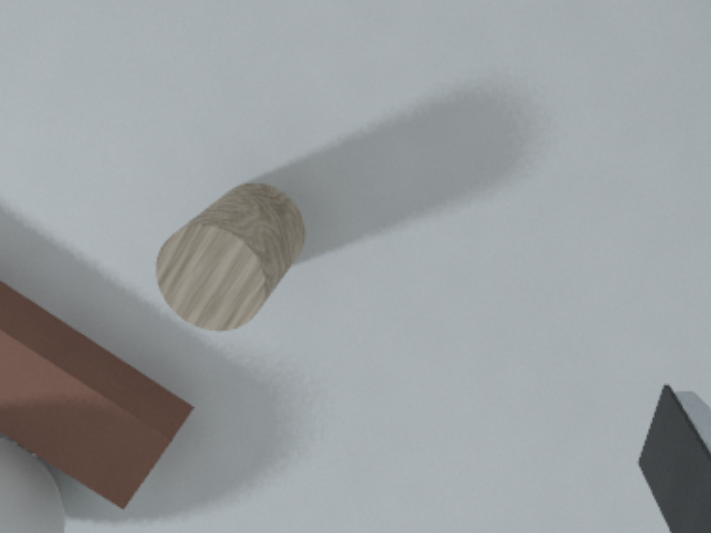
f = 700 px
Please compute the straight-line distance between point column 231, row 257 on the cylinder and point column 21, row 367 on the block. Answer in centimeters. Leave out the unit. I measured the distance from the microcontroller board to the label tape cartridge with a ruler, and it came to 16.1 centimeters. 8.1
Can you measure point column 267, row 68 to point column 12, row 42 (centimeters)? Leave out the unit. 6.2
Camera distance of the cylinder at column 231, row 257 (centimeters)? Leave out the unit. 14.2
